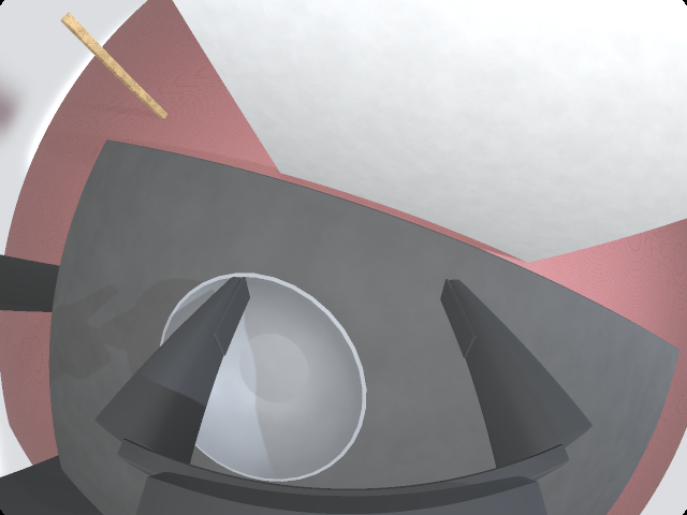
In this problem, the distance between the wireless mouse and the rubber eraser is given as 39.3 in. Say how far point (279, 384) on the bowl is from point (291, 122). About 28.5 in
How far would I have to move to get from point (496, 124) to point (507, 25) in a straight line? About 9.2 in
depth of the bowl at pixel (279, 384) About 9.7 in
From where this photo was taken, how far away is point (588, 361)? About 8.9 in
